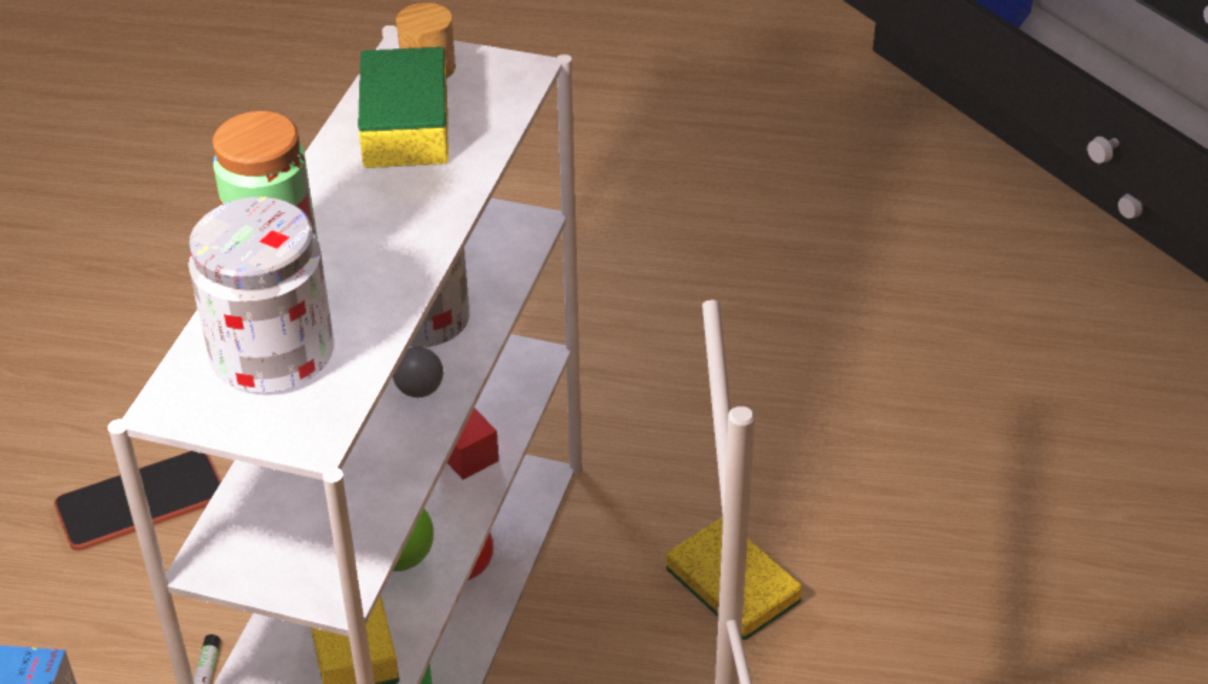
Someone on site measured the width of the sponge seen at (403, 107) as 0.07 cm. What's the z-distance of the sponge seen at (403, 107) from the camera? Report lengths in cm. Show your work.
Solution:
0.07 cm can't be right, so I'll go by the picture.
True span ≈ 6.6 cm
Opposite edges: (357, 108), (445, 106)
Apparent span = sqrt((445 - 357)^2 + (108 - 106)^2) = 88 px
Focal length ≈ 1900 px
Distance = focal length * true span / apparent span = 1900 * 6.6 / 88 = 142.5 cm
